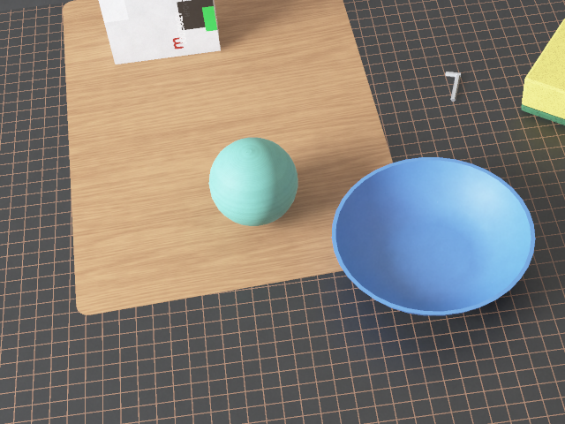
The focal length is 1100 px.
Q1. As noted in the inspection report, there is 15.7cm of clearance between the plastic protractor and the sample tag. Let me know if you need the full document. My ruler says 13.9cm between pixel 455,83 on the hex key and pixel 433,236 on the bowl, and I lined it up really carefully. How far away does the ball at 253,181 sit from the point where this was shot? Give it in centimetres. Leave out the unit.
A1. 66.6

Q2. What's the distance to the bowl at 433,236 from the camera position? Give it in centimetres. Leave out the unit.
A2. 68.7

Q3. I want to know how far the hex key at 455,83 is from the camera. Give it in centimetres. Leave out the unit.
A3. 77.3

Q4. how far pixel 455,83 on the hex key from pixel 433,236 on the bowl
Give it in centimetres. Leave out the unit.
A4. 13.9

